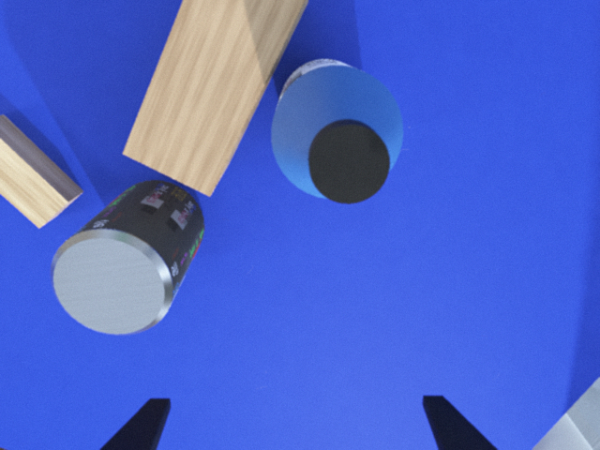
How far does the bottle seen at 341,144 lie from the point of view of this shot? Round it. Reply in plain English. Somewhere near 16 centimeters.
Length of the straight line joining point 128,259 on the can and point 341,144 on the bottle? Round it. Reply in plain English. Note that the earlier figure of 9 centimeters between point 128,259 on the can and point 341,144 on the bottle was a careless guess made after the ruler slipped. 16 centimeters
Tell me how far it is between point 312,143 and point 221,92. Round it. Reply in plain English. It comes to 11 centimeters.
